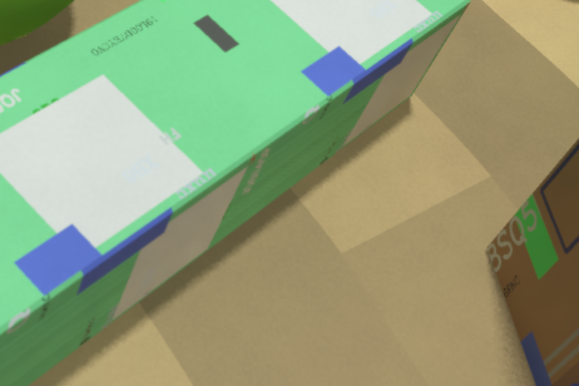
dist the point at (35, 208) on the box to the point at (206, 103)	43 mm
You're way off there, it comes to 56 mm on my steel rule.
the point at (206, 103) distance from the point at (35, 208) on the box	56 mm
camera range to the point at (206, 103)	290 mm
